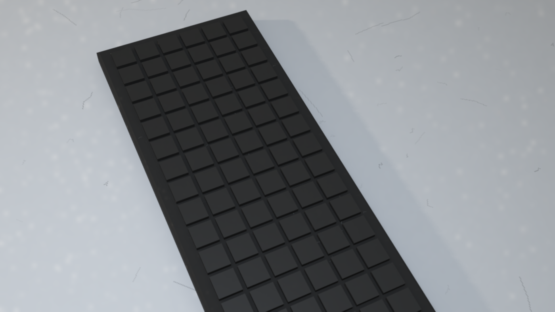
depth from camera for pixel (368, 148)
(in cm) About 49.4 cm
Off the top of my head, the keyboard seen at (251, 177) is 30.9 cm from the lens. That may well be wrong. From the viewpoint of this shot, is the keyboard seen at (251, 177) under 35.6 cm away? No
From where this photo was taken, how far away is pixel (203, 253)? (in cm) About 41.9 cm
